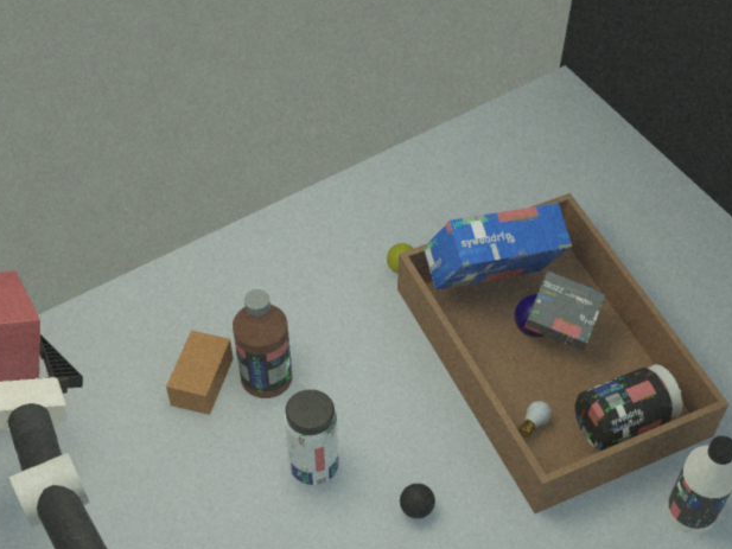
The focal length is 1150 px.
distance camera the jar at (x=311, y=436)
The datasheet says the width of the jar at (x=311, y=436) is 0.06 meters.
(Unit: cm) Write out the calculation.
True span: about 6.0 cm, as given
Endpoints: (286, 438), (337, 435)
Span in pixels = sqrt((337 - 286)^2 + (438 - 435)^2) = 51 px
Depth = focal length * true span / span in pixels = 1150 * 6.0 / 51 = 135.3 cm
